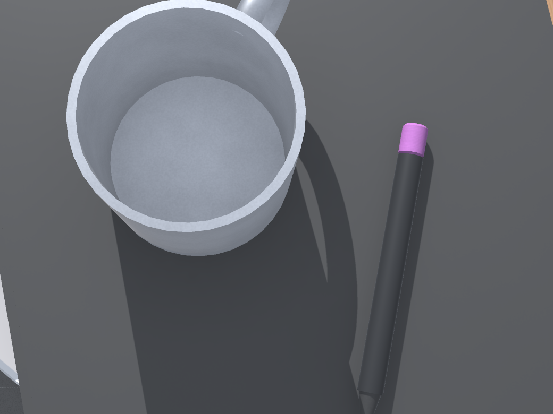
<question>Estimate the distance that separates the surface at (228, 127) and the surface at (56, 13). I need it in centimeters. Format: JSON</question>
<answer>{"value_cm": 8.7}</answer>
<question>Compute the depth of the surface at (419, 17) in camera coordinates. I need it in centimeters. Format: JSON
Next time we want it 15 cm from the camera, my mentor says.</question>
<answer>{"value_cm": 40}</answer>
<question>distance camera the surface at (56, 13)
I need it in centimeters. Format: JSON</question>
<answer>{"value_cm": 39.4}</answer>
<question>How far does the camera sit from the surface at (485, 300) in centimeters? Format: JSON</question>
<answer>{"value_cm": 38.4}</answer>
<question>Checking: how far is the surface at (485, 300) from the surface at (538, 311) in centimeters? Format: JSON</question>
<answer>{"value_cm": 2.1}</answer>
